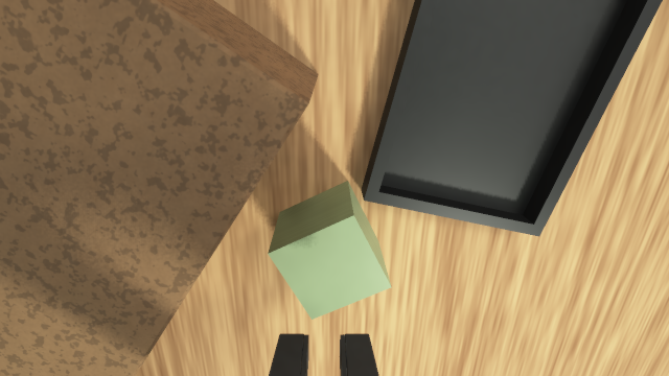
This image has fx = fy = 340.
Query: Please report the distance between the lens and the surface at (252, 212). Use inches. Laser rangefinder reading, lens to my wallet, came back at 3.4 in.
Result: roughly 6.9 in
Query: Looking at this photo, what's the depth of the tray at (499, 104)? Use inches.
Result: roughly 6 in
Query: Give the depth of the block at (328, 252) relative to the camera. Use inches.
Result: roughly 5.5 in
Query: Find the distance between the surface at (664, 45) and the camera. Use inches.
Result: roughly 5.9 in
